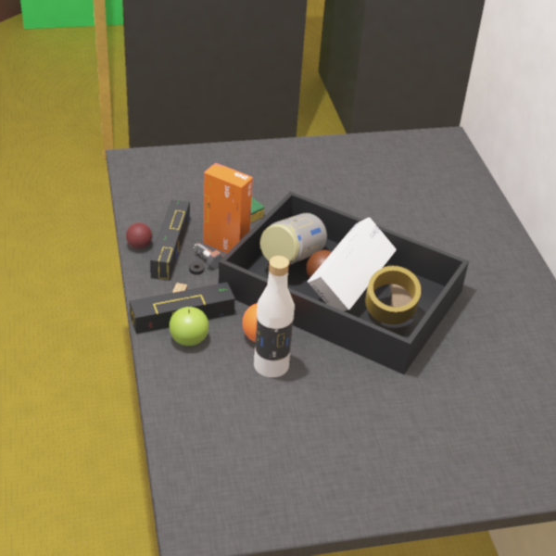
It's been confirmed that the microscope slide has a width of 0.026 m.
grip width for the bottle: 0.06 m.
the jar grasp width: 0.08 m.
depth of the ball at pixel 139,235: 1.93 m.
